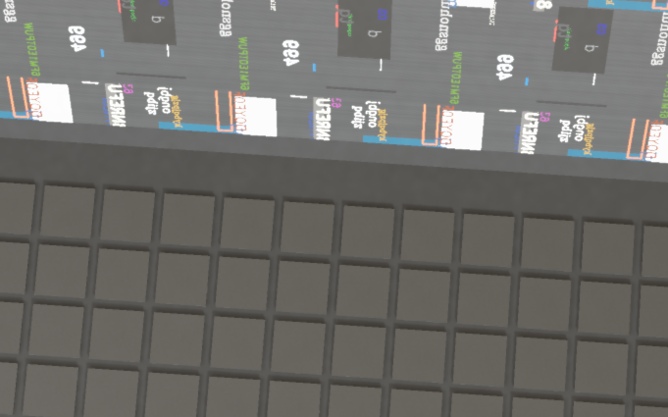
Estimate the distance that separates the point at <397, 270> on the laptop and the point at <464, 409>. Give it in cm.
Measured point to point, the point at <397, 270> on the laptop and the point at <464, 409> are 4.9 cm apart.
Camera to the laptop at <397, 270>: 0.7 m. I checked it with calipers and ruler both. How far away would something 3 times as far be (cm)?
That would be 210 cm.
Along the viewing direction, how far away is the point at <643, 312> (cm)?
The range from the camera to the point at <643, 312> is 69.3 cm.
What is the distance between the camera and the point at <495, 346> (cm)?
The depth at the point at <495, 346> is 69.3 cm.
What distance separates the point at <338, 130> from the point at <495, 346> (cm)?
Straight-line distance, the point at <338, 130> to the point at <495, 346>: 9.2 cm.
